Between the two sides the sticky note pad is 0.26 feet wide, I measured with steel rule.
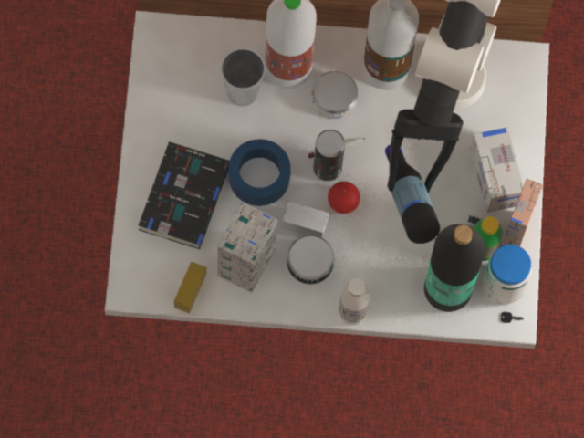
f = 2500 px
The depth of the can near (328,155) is 14.6 feet.
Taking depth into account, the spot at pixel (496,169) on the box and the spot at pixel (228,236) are 1.7 feet apart.
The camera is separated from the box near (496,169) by 14.8 feet.
